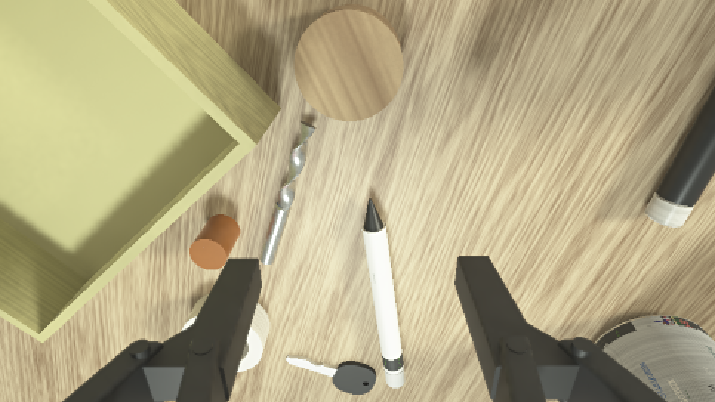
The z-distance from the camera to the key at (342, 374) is 28.4 centimetres.
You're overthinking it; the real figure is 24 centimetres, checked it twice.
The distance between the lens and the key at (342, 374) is 24 centimetres.
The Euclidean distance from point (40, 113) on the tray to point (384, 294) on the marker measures 16.4 centimetres.
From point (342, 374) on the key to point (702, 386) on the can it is 15.8 centimetres.
